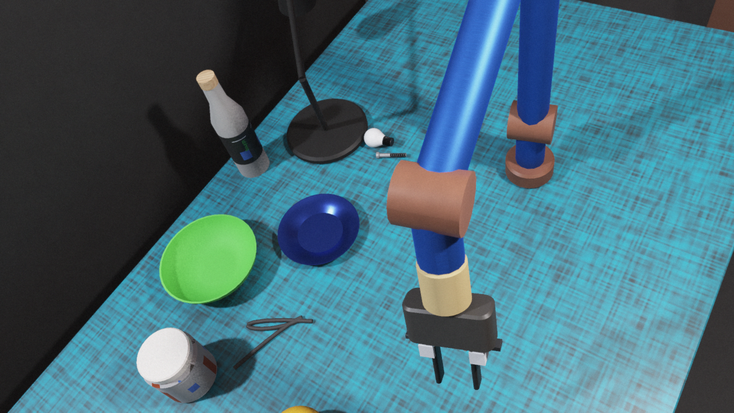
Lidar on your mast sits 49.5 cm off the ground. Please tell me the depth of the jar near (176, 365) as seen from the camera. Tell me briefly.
Roughly 80.6 cm from the viewpoint.
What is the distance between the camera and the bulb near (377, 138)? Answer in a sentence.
It's roughly 106.3 cm from the lens.
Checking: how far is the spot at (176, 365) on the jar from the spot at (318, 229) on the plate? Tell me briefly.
Approximately 32.2 cm.
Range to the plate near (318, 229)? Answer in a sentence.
I'd say 100.4 cm.
